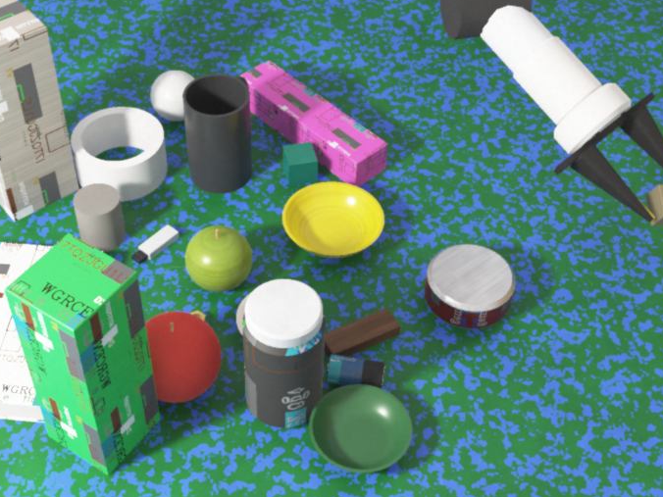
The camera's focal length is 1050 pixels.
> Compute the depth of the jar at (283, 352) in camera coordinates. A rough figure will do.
0.84 meters.
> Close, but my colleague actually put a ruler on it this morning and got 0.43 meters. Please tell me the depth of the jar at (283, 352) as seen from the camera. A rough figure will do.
0.43 meters.
